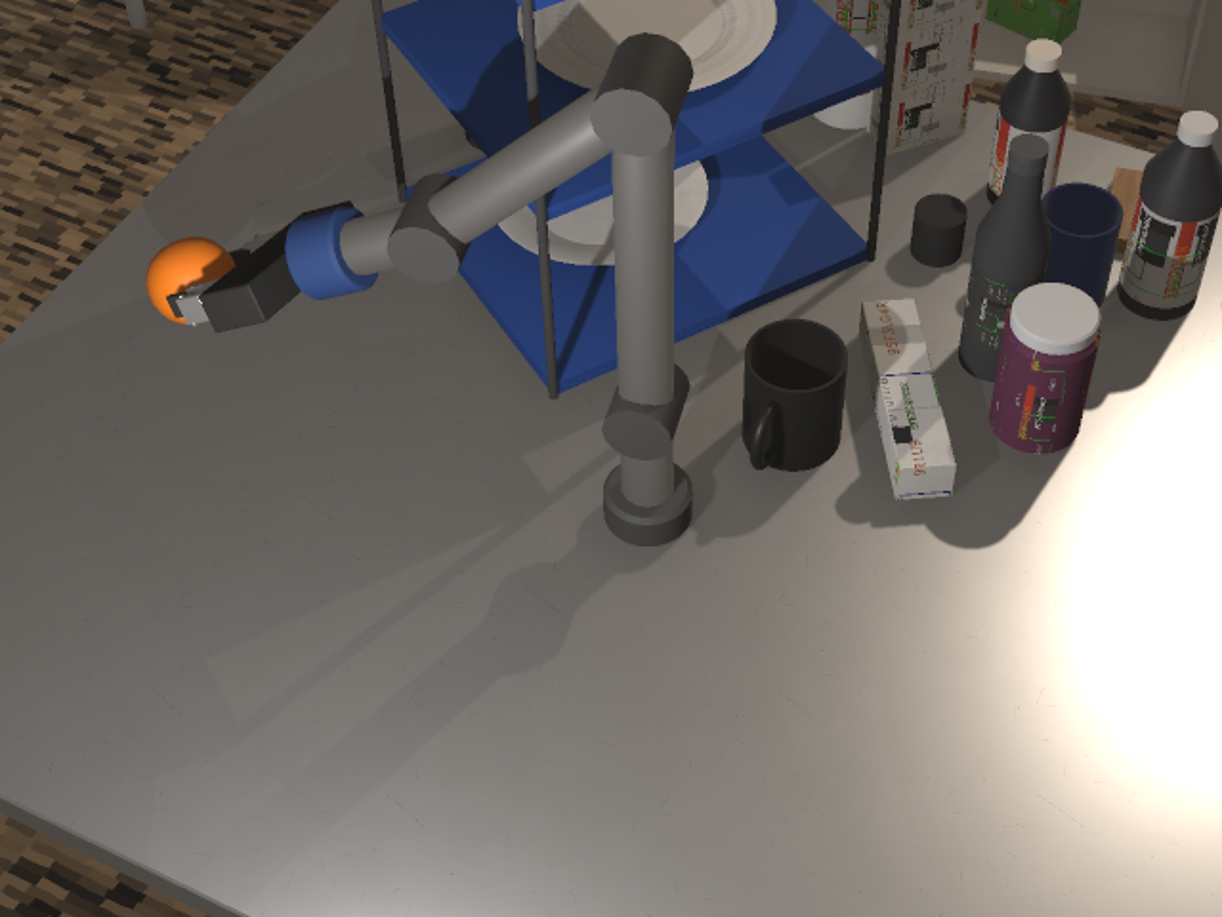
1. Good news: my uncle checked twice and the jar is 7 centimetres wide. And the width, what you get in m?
0.07 metres
